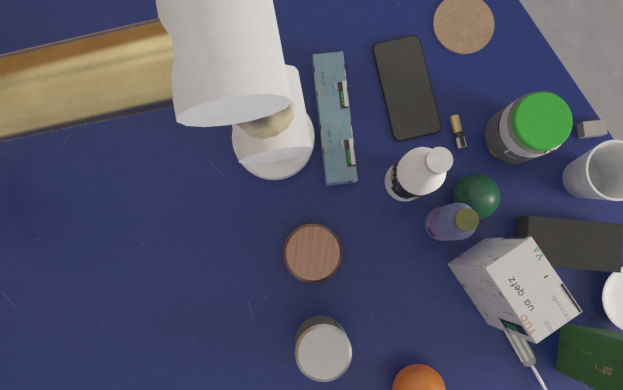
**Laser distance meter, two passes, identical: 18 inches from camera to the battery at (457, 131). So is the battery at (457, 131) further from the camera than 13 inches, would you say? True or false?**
true

